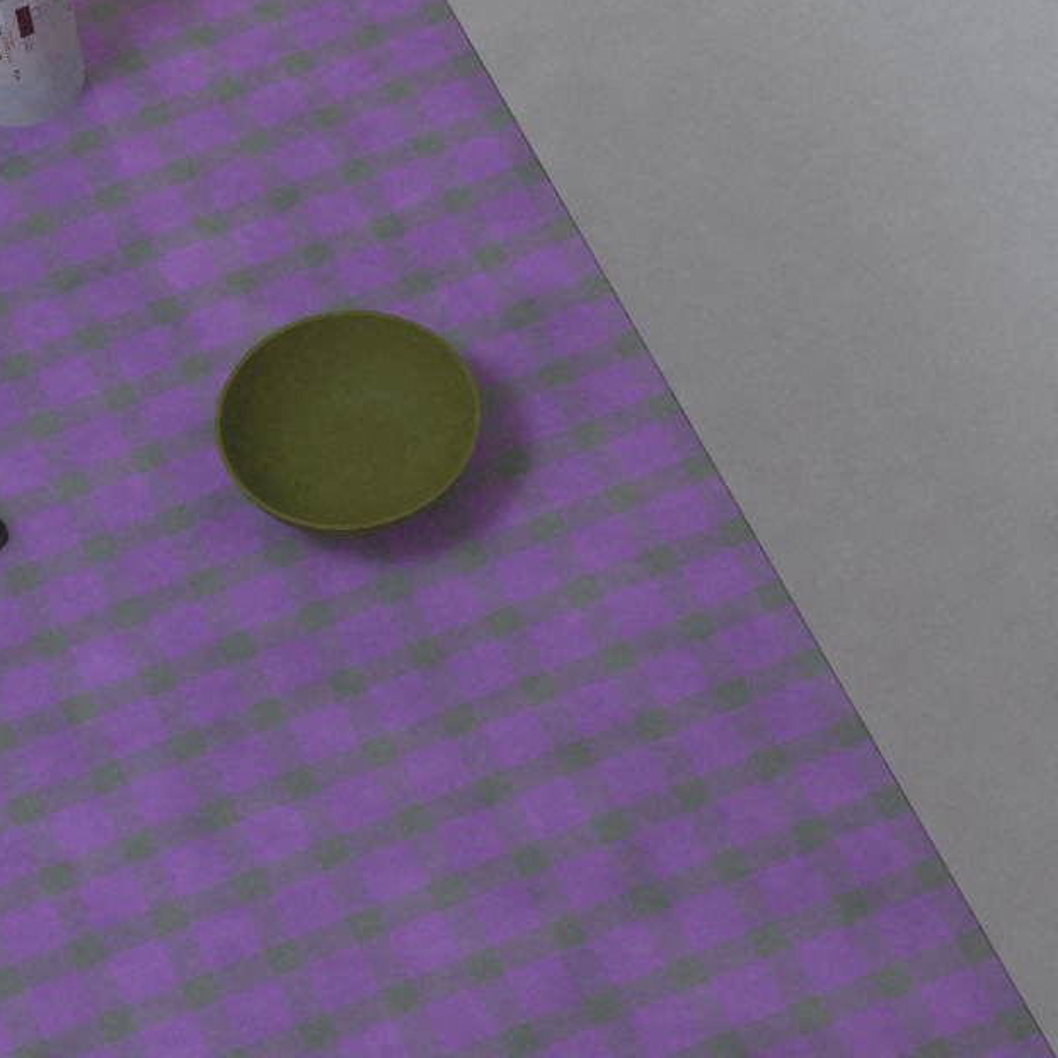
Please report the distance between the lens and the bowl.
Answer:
Maybe 2.17 m.
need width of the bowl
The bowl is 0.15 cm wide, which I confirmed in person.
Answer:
Roughly 0.15 m. The 0.15 cm figure must have the wrong number or unit.
